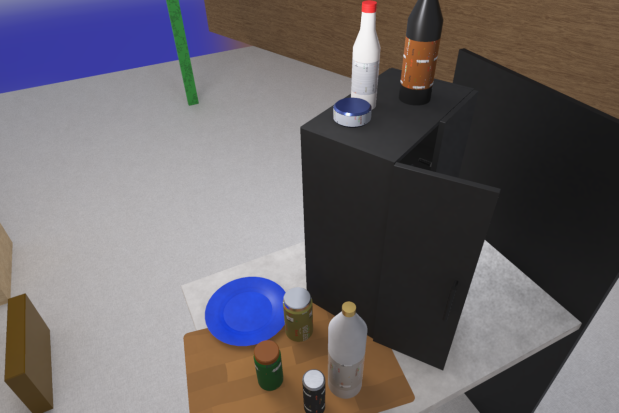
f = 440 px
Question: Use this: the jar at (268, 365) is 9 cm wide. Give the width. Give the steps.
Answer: Actual size = 9.0 cm (your figure)
So the width is 9.0 cm.
